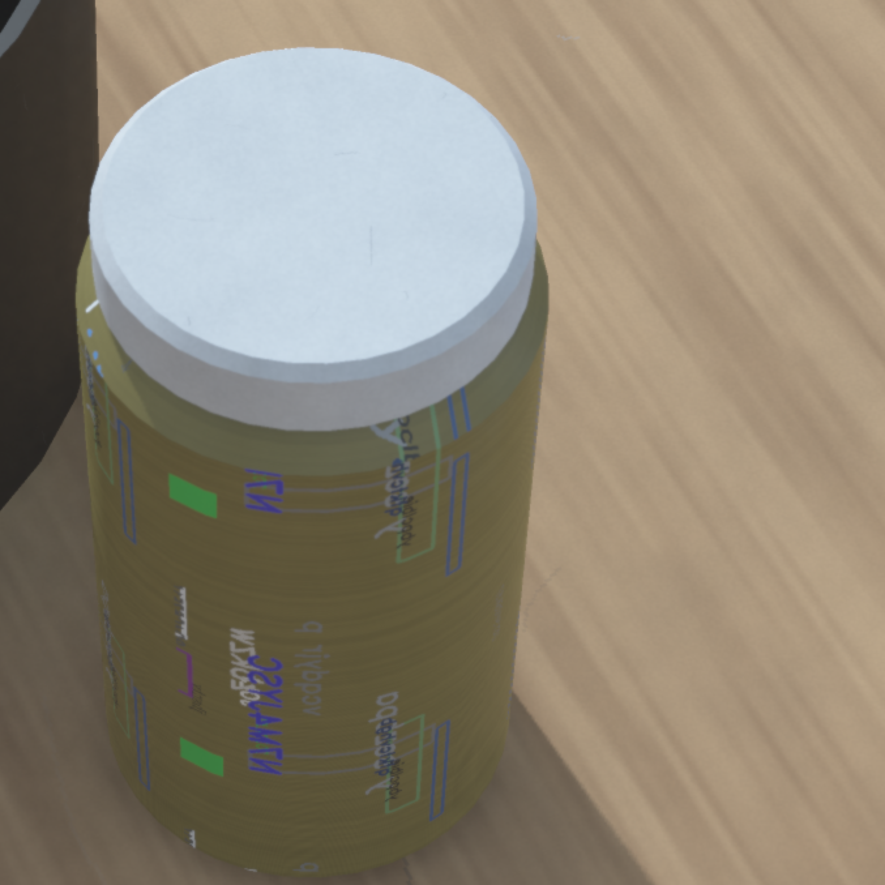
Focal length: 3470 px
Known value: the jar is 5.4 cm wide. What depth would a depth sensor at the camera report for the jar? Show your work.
Actual size ~ 5.4 cm (your figure)
Endpoints: (88, 462), (533, 462)
Size in the image = 533 - 88 = 445 px
Depth = focal length * actual size / size in the image = 3470 * 5.4 / 445 = 42.1 cm
